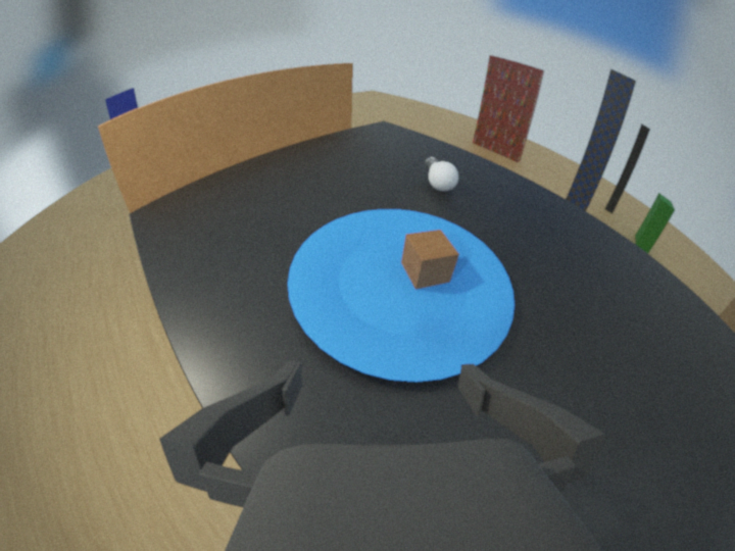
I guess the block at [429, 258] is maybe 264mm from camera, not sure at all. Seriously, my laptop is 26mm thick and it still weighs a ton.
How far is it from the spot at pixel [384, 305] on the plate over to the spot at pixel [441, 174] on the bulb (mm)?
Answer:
272
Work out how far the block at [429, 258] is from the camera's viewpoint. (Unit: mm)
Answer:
292
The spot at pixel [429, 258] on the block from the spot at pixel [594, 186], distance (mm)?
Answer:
1808
